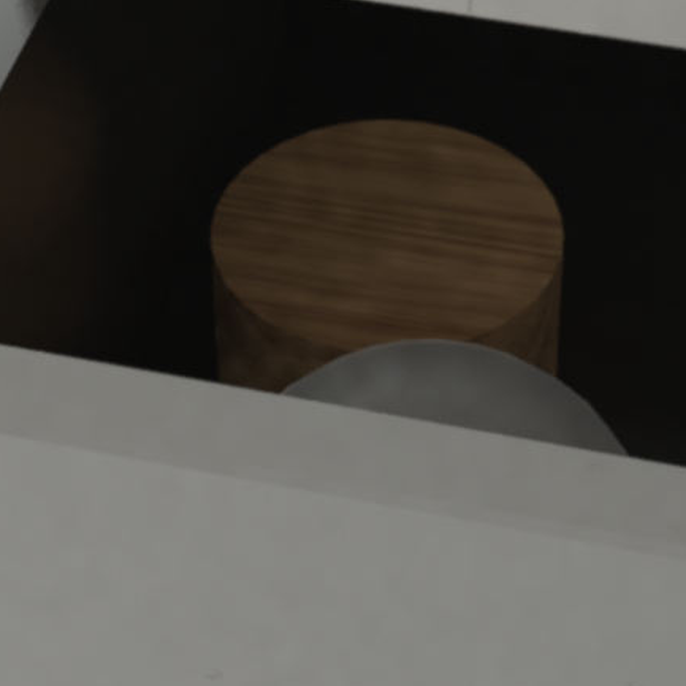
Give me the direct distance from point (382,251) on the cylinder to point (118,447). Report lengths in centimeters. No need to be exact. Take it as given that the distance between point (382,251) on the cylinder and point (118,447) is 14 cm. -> 14 cm
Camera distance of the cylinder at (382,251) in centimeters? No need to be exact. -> 45 cm
